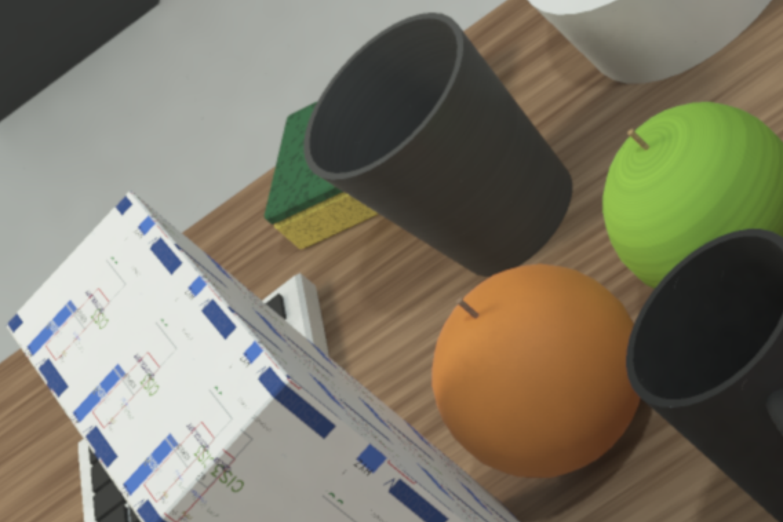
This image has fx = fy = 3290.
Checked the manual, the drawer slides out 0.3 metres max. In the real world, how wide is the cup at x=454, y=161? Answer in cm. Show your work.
Distance from the camera ≈ 131.8 cm
Edge pixels: (398, 226), (494, 74)
Size in the image = √((494 - 398)² + (226 - 74)²) = 180 px
Physical size = distance from the camera · size in the image / focal length = 131.8 · 180 / 3290 = 7.2 cm
